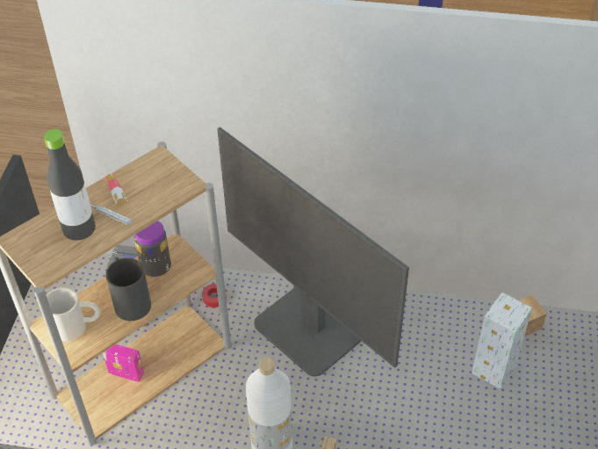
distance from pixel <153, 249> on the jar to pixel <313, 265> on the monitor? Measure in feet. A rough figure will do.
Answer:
1 ft
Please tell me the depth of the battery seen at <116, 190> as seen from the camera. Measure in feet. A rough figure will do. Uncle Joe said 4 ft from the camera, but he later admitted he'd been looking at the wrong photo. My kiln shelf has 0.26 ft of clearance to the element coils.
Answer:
6 ft
